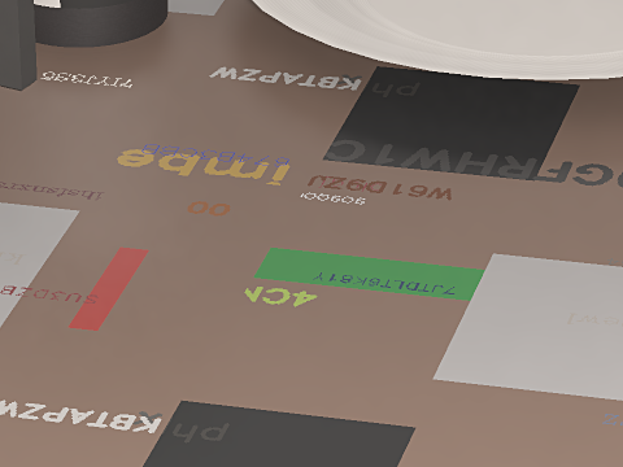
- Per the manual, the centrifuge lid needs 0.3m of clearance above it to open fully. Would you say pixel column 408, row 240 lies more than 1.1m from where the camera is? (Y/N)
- Y
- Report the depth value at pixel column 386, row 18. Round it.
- Around 1.5m
